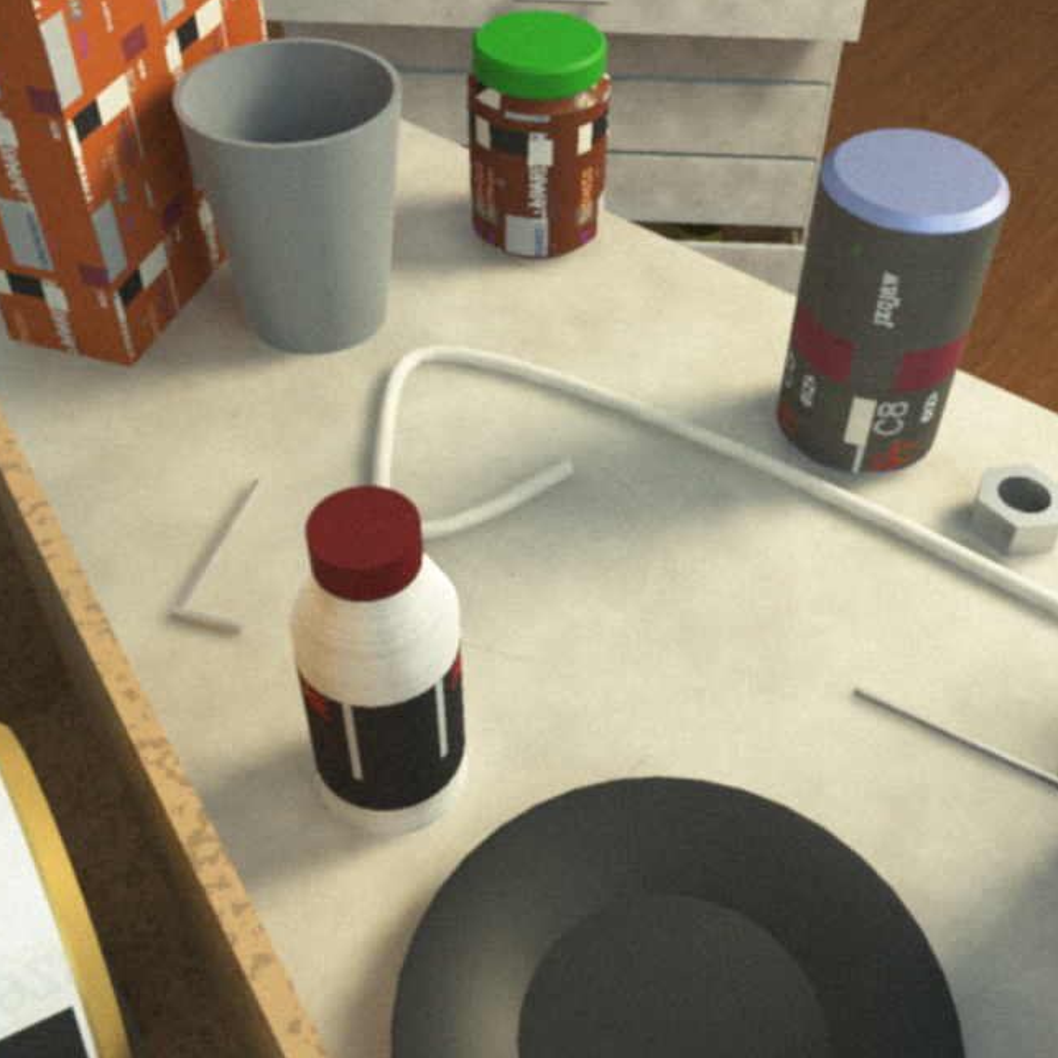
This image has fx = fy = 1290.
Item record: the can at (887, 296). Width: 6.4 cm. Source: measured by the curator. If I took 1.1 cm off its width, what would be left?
5.3 cm.
